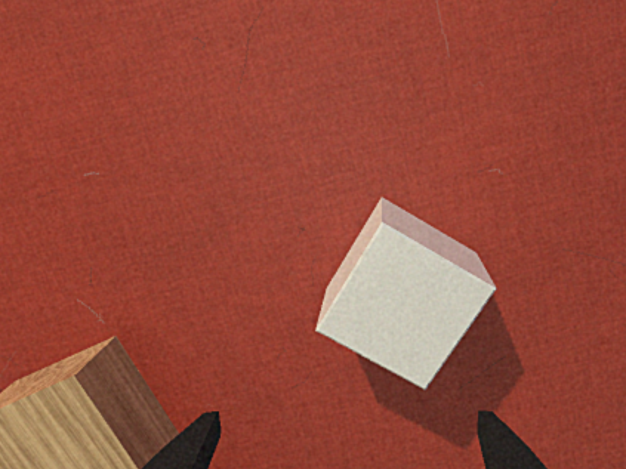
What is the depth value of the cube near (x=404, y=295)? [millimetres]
161 millimetres

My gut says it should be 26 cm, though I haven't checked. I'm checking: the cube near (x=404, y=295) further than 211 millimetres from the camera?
nope

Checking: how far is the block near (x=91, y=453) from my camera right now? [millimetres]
195 millimetres

